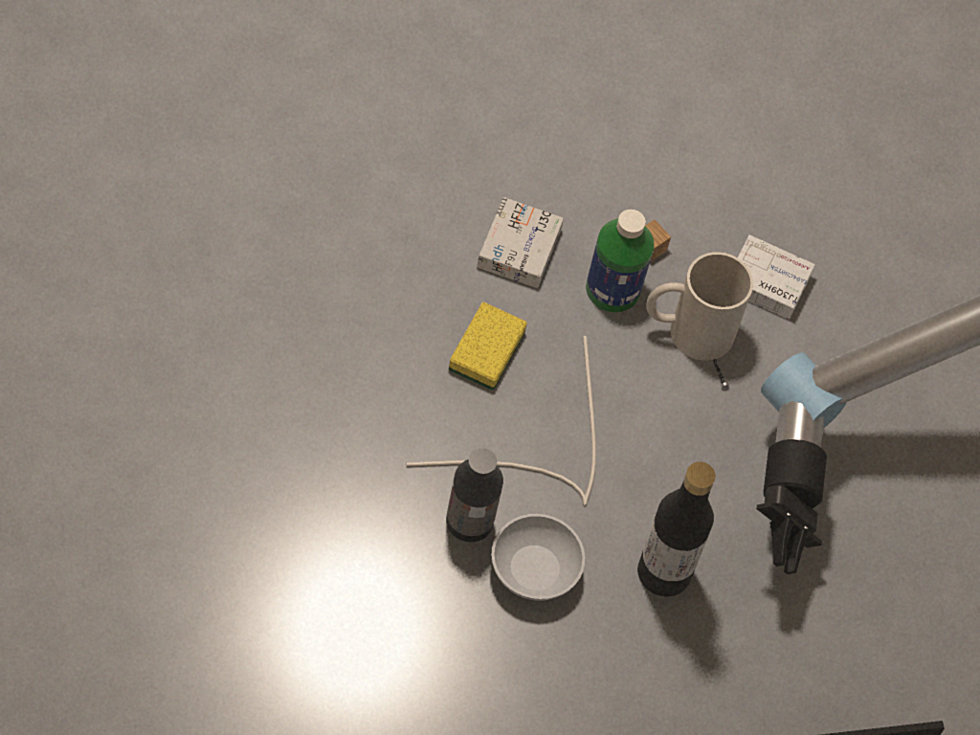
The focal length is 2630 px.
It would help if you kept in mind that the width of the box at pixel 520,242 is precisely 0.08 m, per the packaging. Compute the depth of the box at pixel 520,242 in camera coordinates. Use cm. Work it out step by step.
Real size ≈ 8.0 cm (as stated)
Edge pixels: (489, 231), (551, 253)
Size in the image = √((551 - 489)² + (253 - 231)²) = 66 px
Distance = focal length · real size / size in the image = 2630 · 8.0 / 66 = 318.8 cm
